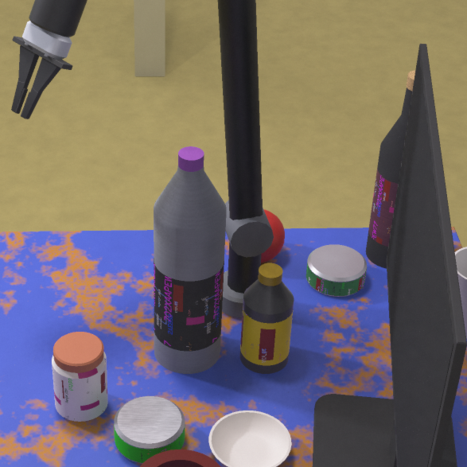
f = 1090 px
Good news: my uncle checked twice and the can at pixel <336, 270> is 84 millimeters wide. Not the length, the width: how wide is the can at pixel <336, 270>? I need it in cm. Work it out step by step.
Physical size = 8.4 cm (your figure)
No estimate is needed, so the answer is 8.4 cm.
